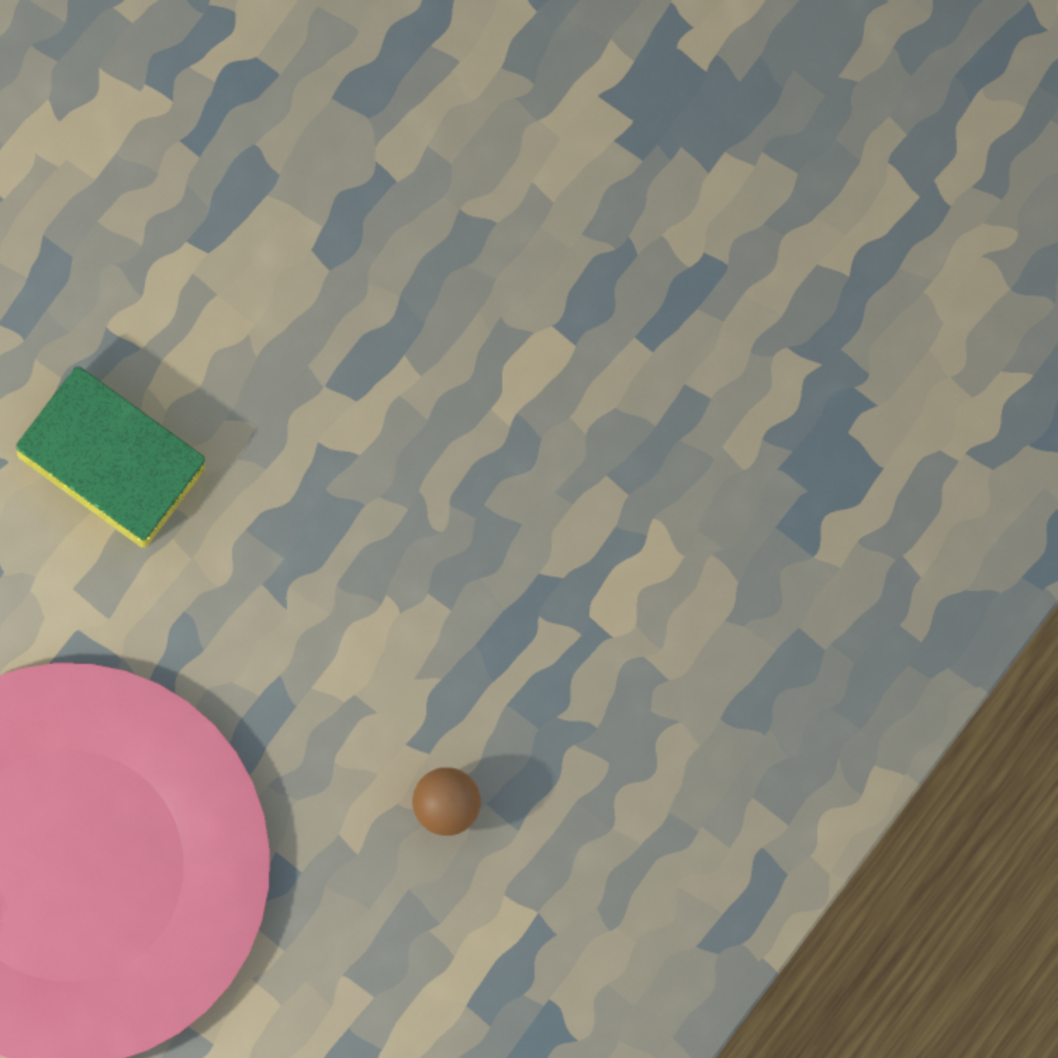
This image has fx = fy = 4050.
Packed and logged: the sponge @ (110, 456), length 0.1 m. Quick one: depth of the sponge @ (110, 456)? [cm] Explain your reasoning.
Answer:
Actual size: about 10.0 cm (from the question)
Opposite edges: (44, 408), (177, 505)
Size in pixels = sqrt((177 - 44)^2 + (505 - 408)^2) = 165 px
Distance from the camera = focal length * actual size / size in pixels = 4050 * 10.0 / 165 = 245.5 cm
